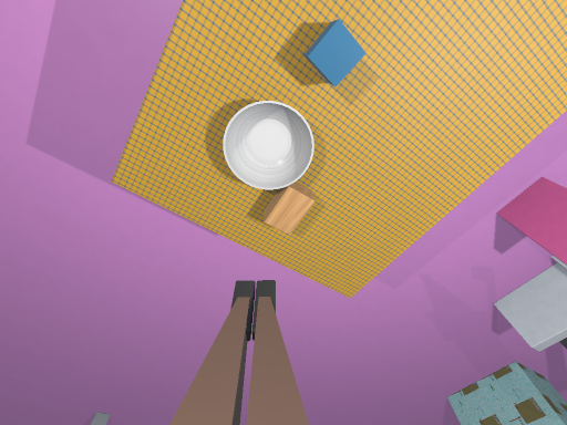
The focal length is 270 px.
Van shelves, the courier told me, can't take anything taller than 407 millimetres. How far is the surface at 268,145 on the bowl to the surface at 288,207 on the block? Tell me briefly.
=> Around 103 millimetres.
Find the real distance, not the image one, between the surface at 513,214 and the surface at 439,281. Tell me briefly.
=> Roughly 574 millimetres in a straight line.
